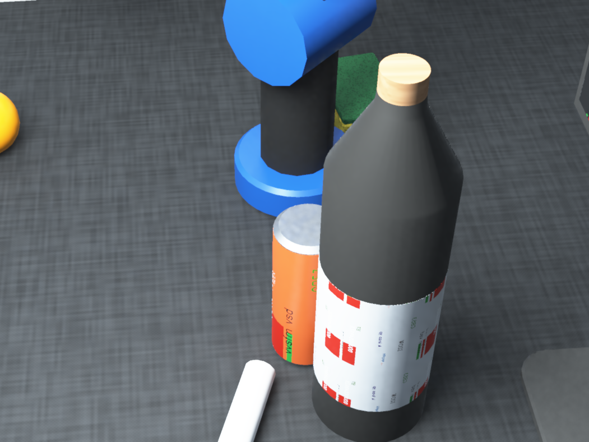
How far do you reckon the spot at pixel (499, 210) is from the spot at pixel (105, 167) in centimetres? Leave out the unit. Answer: 37.6
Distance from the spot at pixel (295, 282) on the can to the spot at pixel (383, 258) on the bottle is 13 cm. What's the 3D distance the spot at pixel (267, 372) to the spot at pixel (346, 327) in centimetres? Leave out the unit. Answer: 11.8
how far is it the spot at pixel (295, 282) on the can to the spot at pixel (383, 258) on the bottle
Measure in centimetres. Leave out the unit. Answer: 13
